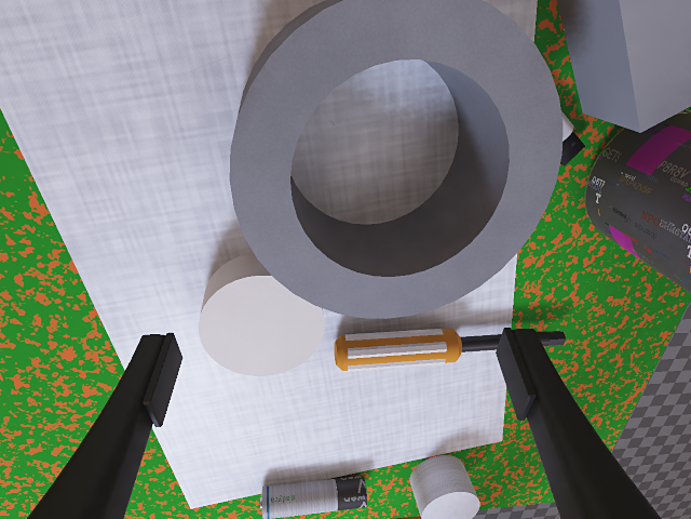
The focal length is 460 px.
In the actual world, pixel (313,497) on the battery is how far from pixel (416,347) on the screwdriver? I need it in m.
0.126 m.
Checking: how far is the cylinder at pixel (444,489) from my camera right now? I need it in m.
0.287 m.
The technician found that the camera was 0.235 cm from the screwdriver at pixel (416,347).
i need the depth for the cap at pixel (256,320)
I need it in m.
0.207 m.
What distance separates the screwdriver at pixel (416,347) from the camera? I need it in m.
That 0.235 cm doesn't fit this picture. I'd estimate 0.235 m.
